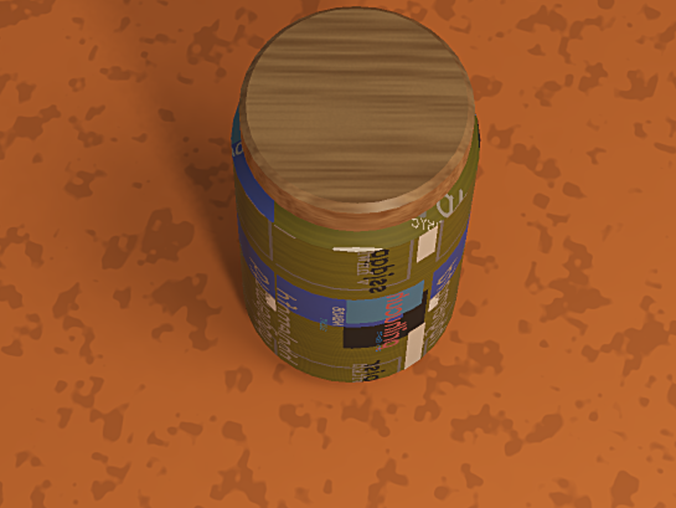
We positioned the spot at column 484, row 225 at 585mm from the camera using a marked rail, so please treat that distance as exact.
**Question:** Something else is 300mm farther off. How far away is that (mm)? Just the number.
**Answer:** 885

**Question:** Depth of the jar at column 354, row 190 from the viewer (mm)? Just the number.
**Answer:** 465

